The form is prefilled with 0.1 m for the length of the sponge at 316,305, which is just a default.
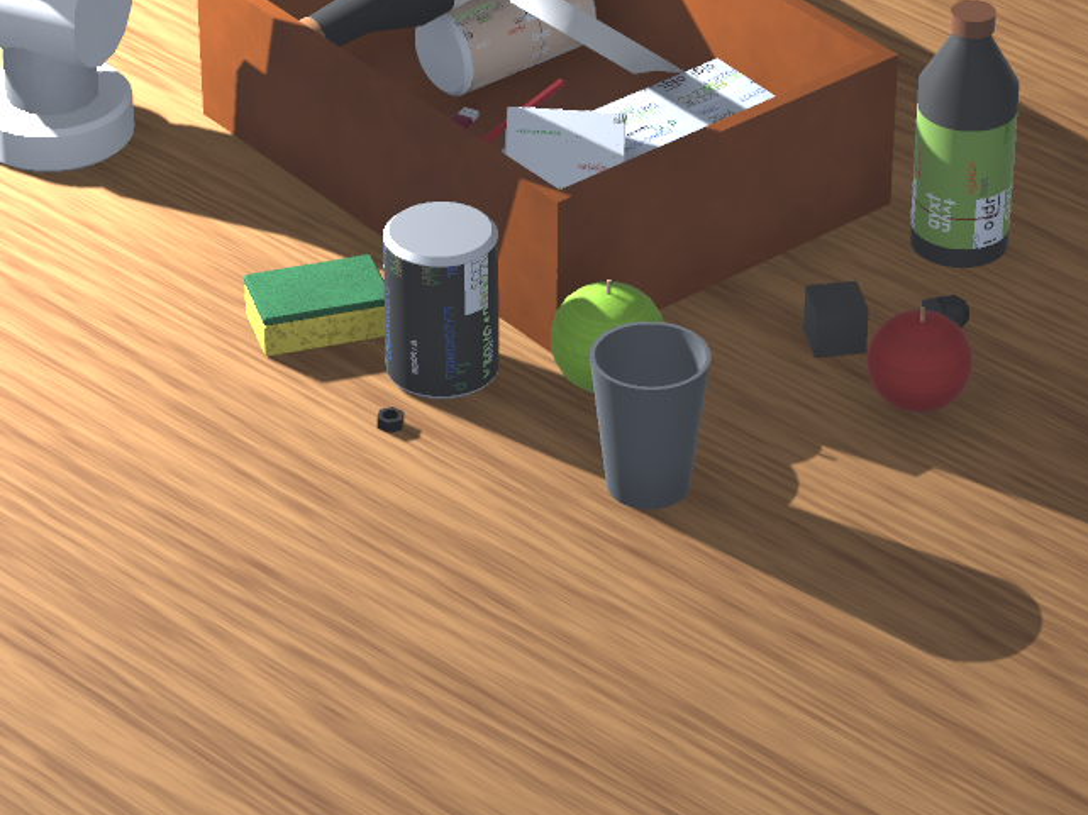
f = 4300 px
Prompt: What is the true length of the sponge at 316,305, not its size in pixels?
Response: ~0.09 m

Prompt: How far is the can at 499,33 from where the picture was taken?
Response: ~3.07 m

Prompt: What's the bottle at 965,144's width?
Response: ~0.07 m

